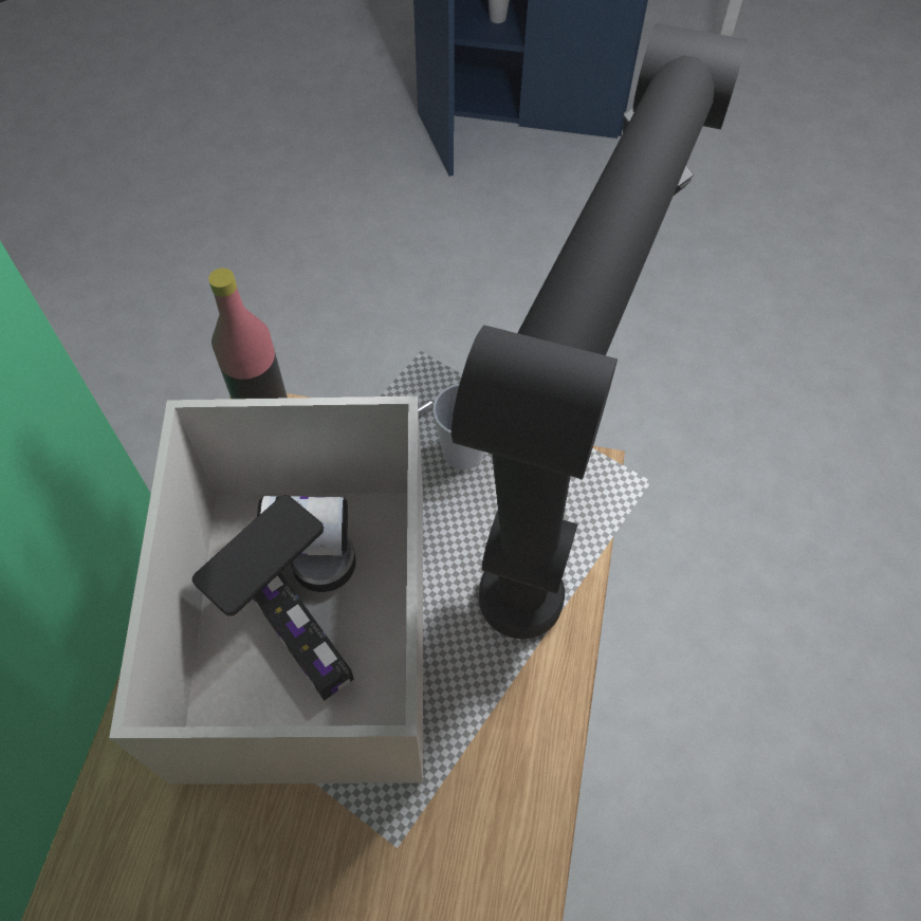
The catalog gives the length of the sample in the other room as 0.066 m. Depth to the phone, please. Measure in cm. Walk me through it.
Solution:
Physical size ≈ 15.5 cm
Edges: (209, 599), (305, 509)
Size in pixels = √((305 - 209)² + (599 - 509)²) = 132 px
Focal length ≈ 900 px
Distance = focal length · physical size / size in pixels = 900 · 15.5 / 132 = 105.7 cm
